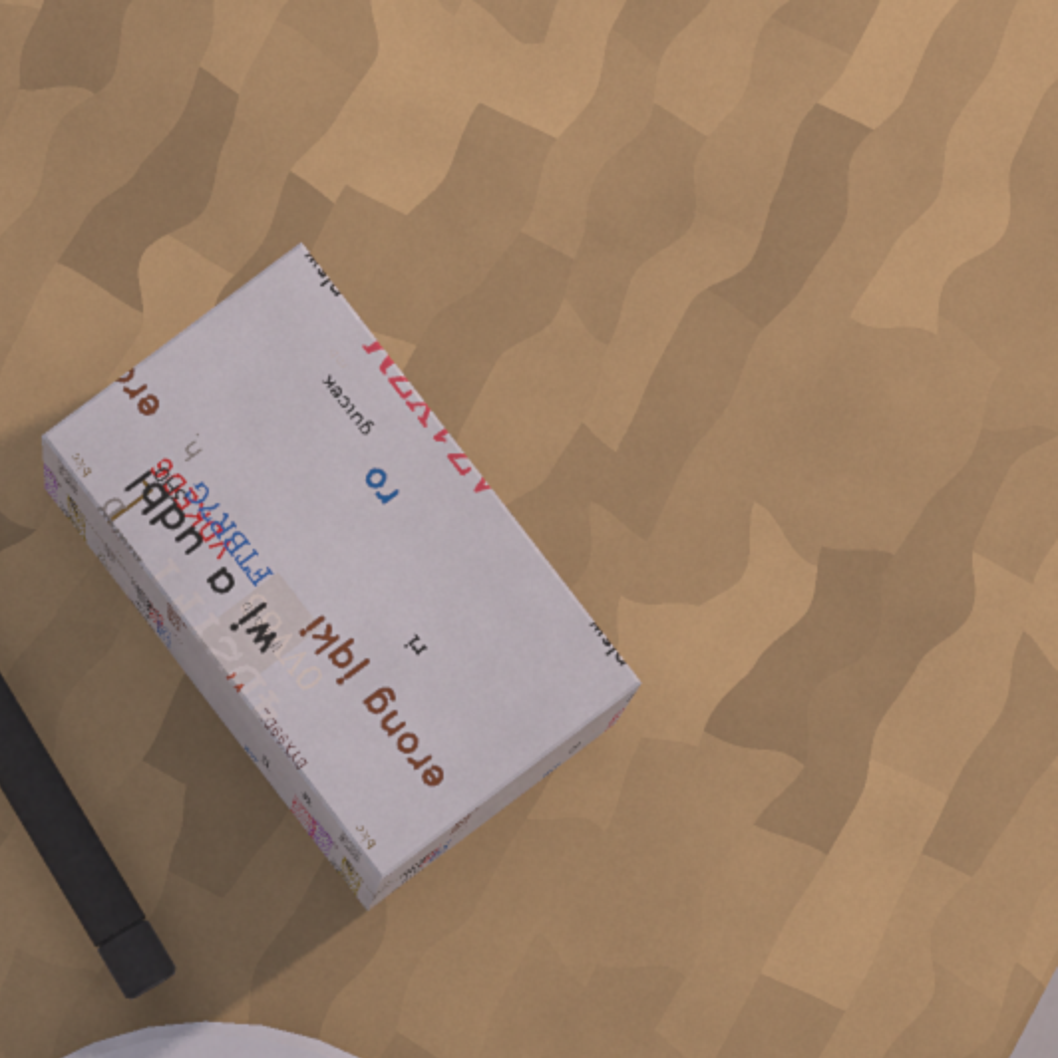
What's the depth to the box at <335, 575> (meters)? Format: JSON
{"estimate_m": 1.38}
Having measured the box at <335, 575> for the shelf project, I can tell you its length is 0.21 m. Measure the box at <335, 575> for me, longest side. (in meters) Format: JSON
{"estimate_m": 0.21}
